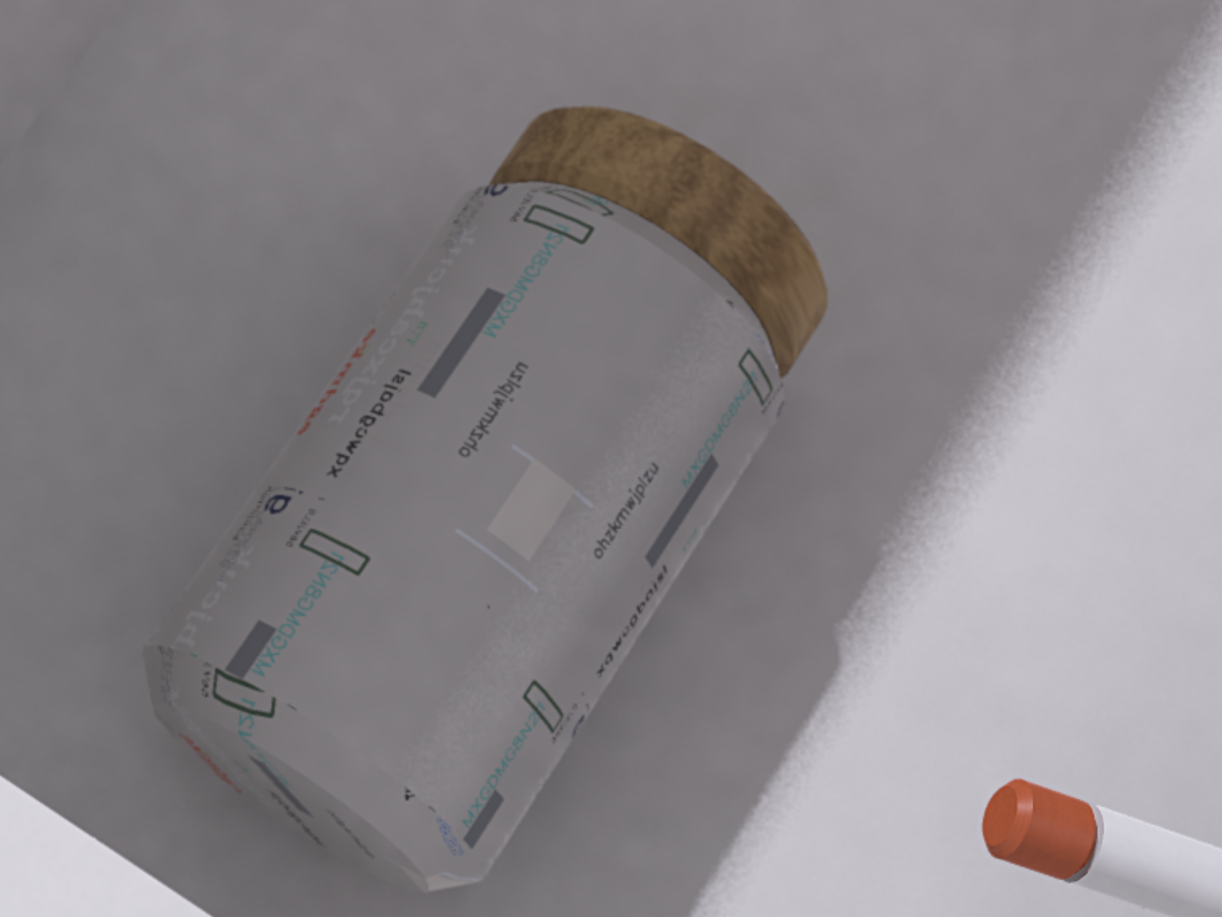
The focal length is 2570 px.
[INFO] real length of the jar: 12.1 cm
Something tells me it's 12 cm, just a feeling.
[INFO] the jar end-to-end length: 12.1 cm
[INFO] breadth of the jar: 5.9 cm
